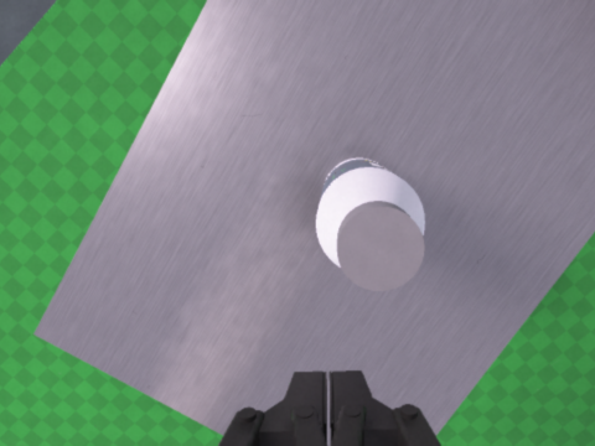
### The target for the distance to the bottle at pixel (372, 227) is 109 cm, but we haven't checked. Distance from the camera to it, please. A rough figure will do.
14 cm, roughly.

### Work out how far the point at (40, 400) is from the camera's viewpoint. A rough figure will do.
Depth: 33 cm.

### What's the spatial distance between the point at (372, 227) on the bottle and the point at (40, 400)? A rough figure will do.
Straight line: 32 cm.

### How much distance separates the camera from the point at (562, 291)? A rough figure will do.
It's 28 cm away.

